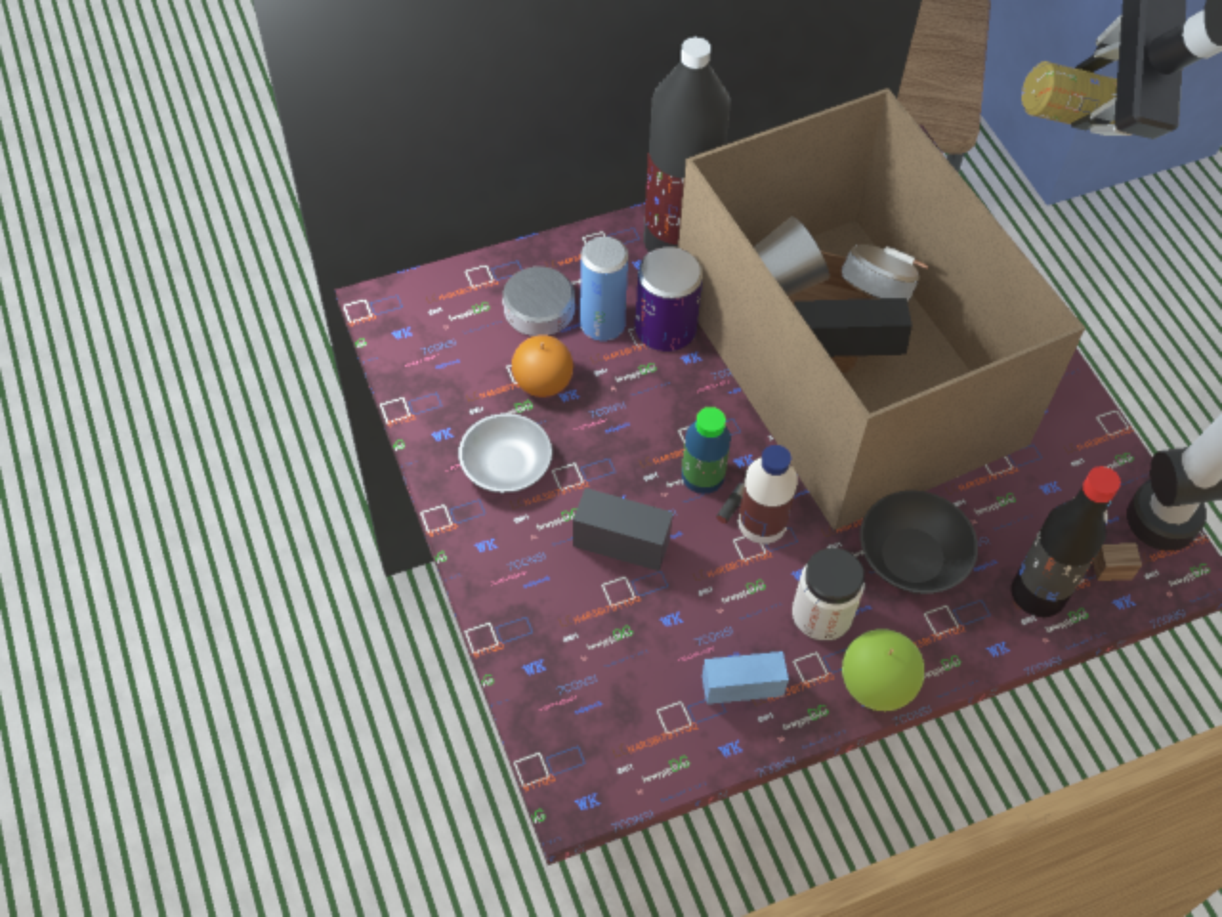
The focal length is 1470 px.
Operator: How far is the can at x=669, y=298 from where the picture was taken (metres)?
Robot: 1.66 m
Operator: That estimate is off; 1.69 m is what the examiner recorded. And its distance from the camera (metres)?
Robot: 1.69 m
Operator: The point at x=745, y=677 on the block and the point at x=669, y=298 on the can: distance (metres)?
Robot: 0.45 m
